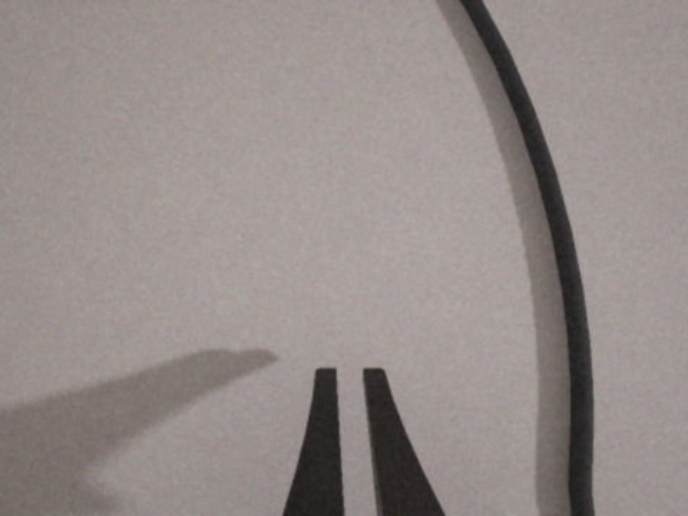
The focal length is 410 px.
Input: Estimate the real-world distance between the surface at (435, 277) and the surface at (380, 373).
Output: 4.4 cm.
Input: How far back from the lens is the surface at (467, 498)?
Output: 13.6 cm.
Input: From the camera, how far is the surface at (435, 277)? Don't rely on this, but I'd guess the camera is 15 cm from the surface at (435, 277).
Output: 14.8 cm.
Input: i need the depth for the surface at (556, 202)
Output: 14.9 cm.
